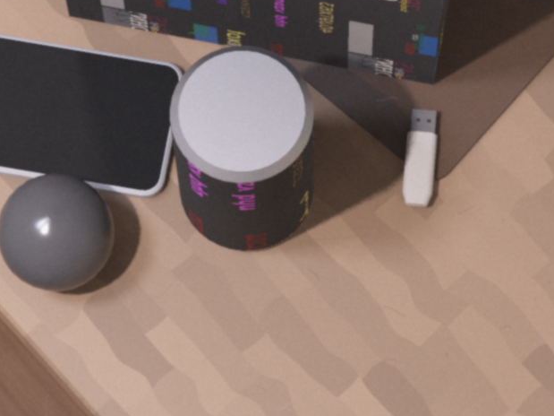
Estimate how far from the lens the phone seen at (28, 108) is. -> 161 cm
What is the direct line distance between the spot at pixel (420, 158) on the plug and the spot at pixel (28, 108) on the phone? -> 20 cm
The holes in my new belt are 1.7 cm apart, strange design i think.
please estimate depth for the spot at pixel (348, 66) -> 162 cm
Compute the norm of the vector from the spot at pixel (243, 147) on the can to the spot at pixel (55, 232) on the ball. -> 11 cm
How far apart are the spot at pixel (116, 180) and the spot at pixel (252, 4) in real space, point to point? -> 11 cm
